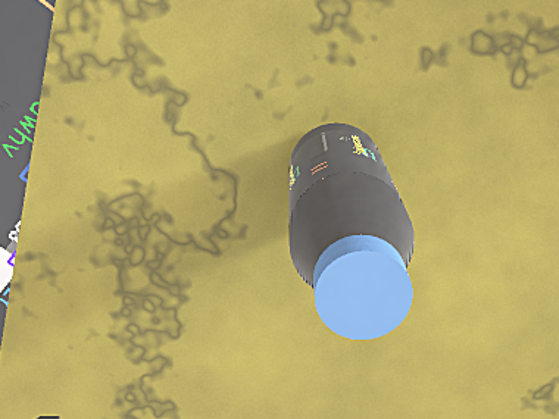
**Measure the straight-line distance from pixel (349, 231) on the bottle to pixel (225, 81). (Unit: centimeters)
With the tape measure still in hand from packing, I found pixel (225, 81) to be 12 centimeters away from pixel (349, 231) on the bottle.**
12 centimeters

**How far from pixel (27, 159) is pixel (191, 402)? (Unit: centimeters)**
14 centimeters

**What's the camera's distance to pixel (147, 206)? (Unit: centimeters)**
32 centimeters

